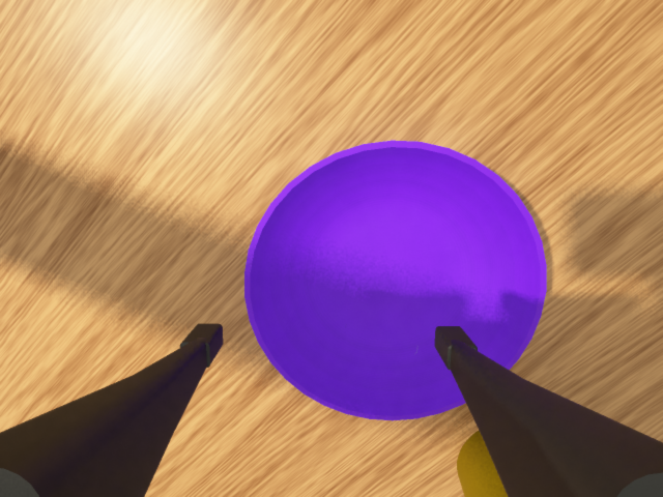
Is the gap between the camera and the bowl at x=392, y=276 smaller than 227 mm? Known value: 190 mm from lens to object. yes
